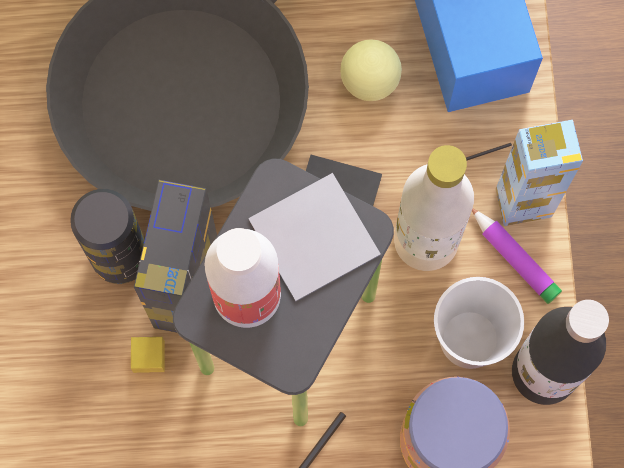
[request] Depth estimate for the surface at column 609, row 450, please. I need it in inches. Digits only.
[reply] 86.4
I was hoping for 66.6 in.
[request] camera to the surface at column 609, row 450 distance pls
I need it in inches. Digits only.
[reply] 86.4
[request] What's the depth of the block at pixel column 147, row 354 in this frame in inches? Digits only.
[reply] 54.6
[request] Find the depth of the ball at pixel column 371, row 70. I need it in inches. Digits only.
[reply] 55.9
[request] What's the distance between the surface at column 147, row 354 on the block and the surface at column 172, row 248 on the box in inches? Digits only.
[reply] 6.3
